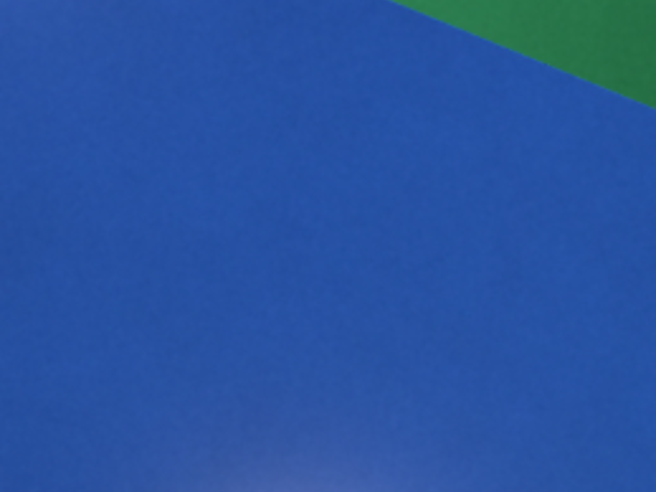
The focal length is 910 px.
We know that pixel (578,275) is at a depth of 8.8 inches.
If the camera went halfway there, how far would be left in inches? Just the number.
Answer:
4.4
